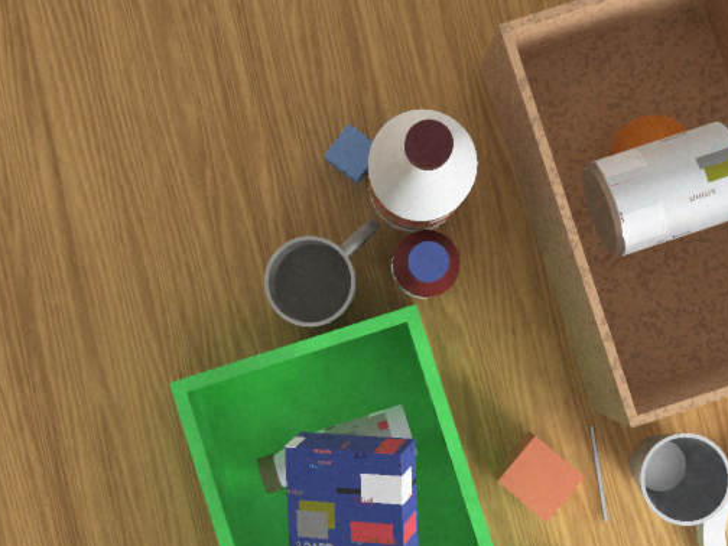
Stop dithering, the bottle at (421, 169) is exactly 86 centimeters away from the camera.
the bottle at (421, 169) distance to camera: 86 centimeters
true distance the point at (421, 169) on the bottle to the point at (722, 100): 38.6 centimeters
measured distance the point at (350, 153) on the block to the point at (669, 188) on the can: 26.1 centimeters
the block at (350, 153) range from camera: 110.4 centimeters
